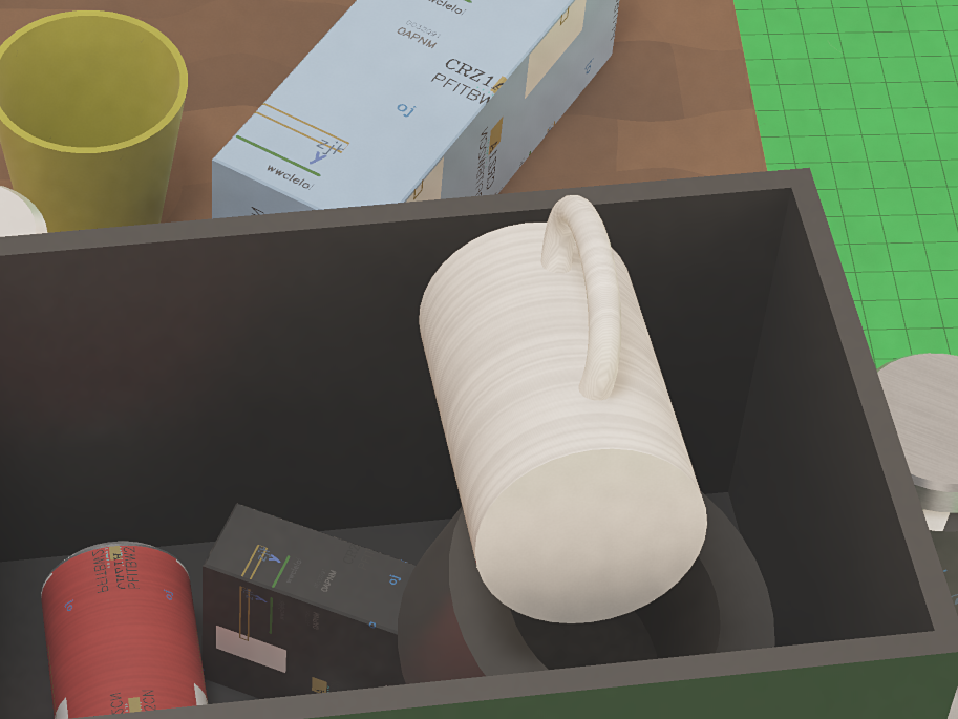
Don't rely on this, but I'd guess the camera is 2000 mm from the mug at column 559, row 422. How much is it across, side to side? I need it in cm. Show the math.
Distance from the camera ≈ 100.5 cm
Edges: (449, 452), (664, 382)
Size in pixels = √((664 − 449)² + (452 − 382)²) = 226 px
Focal length ≈ 3220 px
Physical size = distance from the camera × size in pixels ÷ focal length = 100.5 × 226 ÷ 3220 = 7.1 cm
